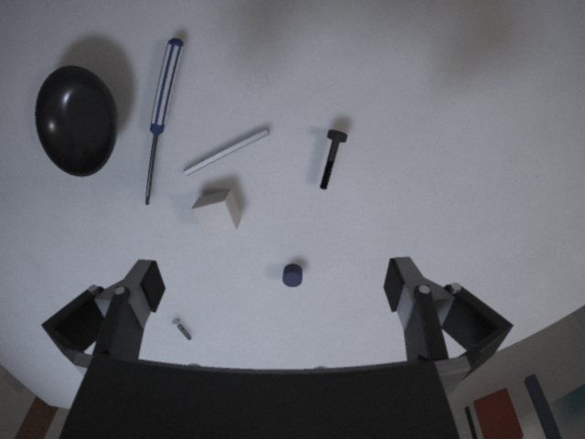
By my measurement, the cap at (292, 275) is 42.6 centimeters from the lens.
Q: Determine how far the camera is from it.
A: 42.6 centimeters.
